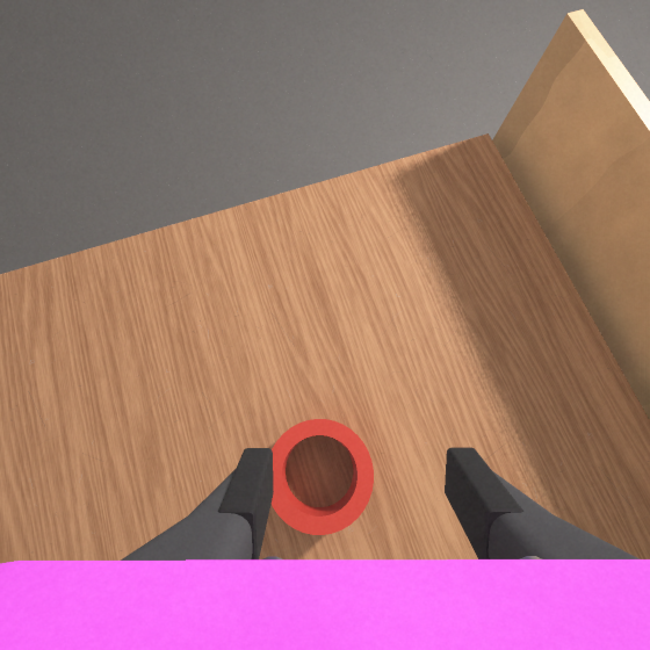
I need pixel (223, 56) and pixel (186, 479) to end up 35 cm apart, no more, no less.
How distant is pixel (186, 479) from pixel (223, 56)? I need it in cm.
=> 179.3
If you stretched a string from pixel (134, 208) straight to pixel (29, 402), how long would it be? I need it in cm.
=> 115.5
